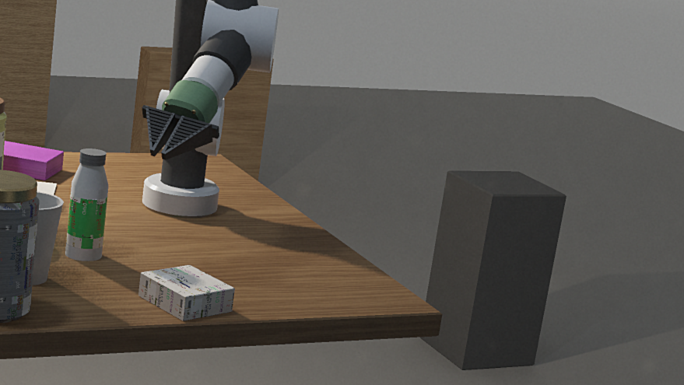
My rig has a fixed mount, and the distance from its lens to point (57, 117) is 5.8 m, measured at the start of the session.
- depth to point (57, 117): 5.8 m
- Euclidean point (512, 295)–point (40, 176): 1.93 m
